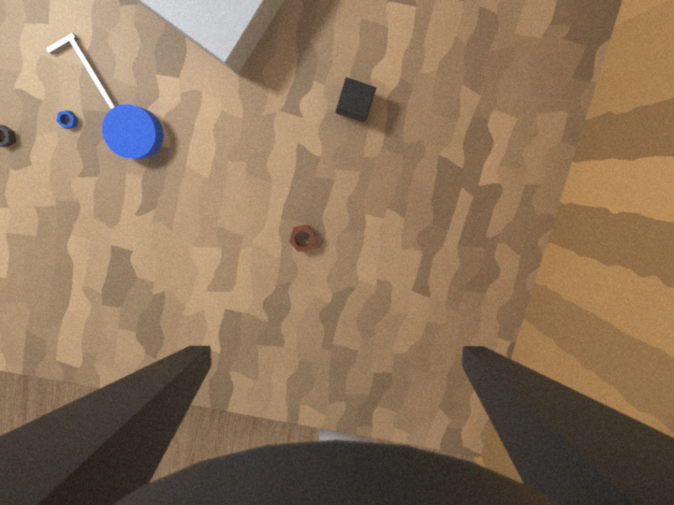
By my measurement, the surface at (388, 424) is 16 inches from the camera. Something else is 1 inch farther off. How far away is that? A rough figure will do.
It works out to 17 inches.
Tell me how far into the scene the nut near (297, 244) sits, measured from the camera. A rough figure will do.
14 inches from the camera.
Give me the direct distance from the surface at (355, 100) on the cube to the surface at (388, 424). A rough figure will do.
It comes to 12 inches.
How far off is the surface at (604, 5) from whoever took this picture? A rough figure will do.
It's 13 inches away.
